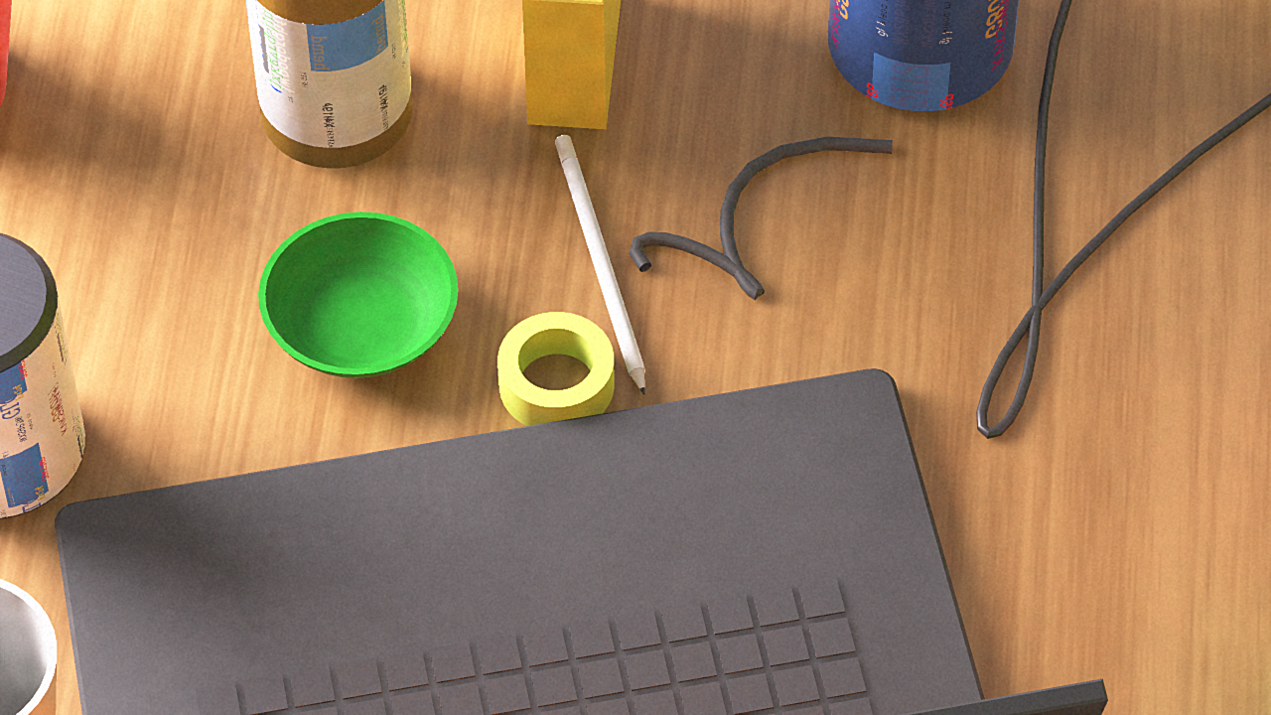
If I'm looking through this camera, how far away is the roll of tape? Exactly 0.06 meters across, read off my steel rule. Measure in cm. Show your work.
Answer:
Real span ≈ 6.0 cm (given)
Opposite edges: (499, 375), (612, 356)
Span in the image = √((612 − 499)² + (375 − 356)²) = 115 px
Focal length ≈ 4390 px
Depth = focal length × real span / span in the image = 4390 × 6.0 / 115 = 229.0 cm
